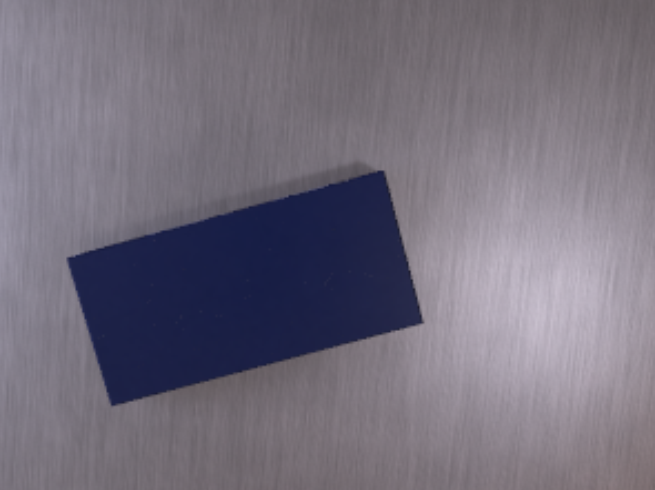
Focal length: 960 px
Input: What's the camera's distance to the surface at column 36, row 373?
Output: ~0.385 metres
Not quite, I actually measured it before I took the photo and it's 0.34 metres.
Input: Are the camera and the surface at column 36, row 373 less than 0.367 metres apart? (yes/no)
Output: yes
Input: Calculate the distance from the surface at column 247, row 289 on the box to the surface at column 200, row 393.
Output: ~0.05 metres
